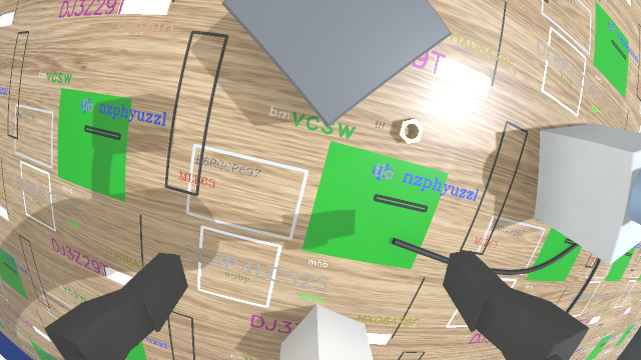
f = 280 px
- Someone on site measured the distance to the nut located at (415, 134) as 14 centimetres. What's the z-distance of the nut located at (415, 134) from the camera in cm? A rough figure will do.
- Using the given value, 14 centimetres.
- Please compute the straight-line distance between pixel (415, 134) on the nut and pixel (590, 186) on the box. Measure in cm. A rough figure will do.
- 11 centimetres
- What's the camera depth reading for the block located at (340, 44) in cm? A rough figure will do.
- 8 centimetres.
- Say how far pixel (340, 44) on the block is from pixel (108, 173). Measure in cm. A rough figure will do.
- 16 centimetres
